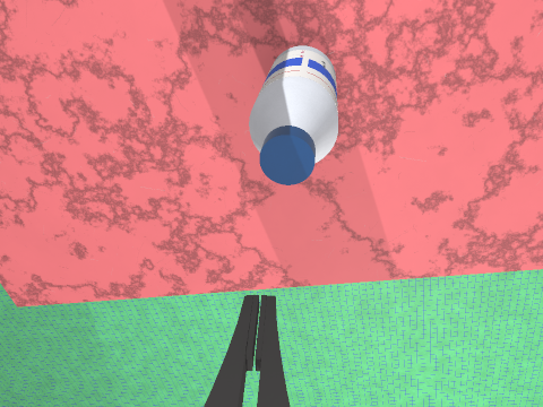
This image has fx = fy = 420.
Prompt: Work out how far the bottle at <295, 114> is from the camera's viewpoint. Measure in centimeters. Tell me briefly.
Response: I'd estimate 23.5 cm.

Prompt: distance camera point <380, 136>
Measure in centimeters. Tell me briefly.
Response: 37.1 cm or so.

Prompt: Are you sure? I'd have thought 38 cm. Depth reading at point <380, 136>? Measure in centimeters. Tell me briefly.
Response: It's 37.1 cm away.

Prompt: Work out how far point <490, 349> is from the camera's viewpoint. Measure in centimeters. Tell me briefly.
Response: Maybe 159.4 cm.

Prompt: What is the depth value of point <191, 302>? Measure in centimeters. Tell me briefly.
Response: About 163.7 cm from the camera.

